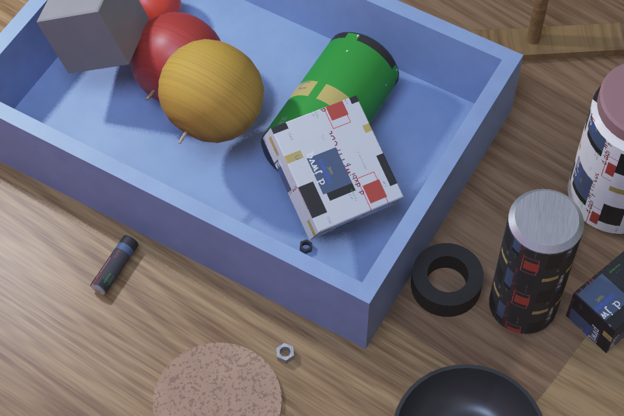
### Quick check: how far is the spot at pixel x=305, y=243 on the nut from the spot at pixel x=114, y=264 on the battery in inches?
6

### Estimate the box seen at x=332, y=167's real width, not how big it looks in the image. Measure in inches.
3.1

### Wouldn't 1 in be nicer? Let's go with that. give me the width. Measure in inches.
3.1

